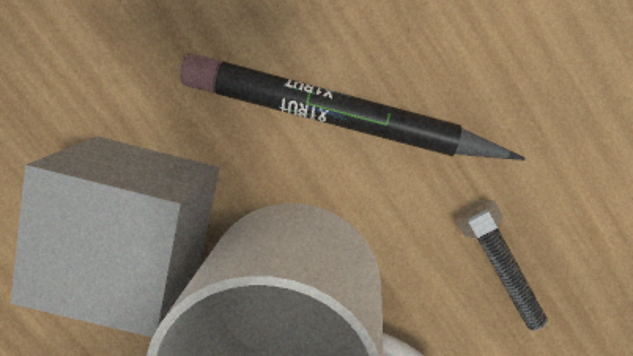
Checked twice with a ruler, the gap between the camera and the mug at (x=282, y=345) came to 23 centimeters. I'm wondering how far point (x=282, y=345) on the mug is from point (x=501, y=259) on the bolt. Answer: Roughly 9.2 centimeters.
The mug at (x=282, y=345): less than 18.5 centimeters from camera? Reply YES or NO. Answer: NO.
